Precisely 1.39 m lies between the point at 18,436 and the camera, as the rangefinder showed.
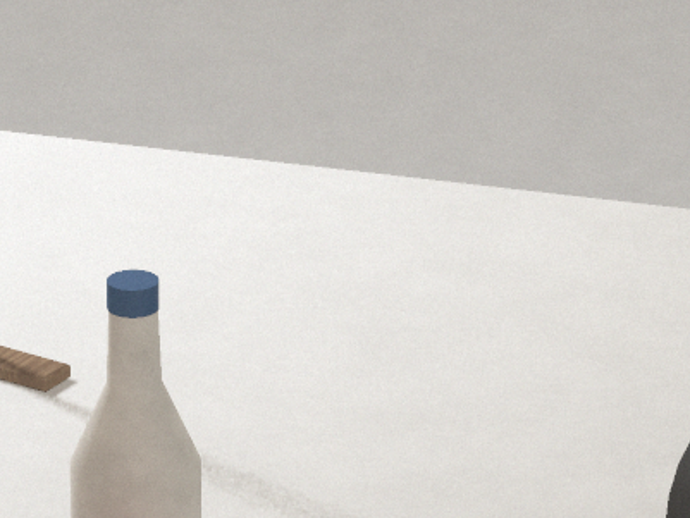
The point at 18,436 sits 1.39 m from the camera.
